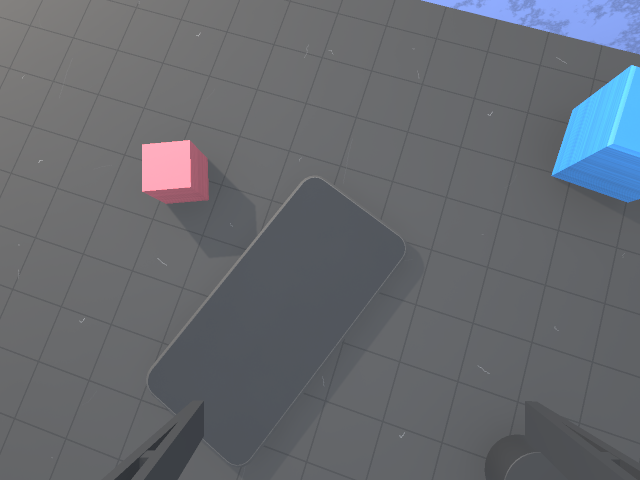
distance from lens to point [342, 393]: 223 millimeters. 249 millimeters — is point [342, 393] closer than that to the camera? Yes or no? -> yes
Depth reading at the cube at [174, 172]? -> approximately 217 millimeters
